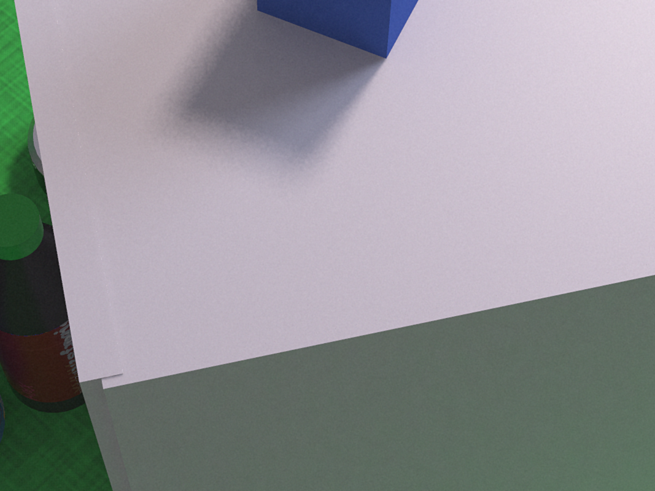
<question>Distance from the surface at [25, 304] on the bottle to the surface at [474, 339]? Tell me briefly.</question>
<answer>32.7 centimeters or so.</answer>
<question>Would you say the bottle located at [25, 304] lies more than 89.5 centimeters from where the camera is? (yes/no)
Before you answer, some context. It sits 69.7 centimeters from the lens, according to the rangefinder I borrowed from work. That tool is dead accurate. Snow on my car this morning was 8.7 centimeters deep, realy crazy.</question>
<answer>no</answer>
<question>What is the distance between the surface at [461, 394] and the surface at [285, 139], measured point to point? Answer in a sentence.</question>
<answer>It comes to 10.3 centimeters.</answer>
